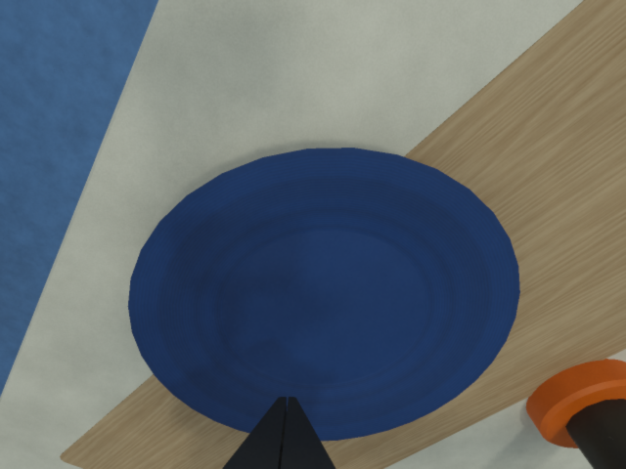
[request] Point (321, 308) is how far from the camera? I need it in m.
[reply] About 0.201 meters.
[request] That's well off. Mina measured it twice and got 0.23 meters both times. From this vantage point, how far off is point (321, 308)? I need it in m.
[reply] 0.23 meters.
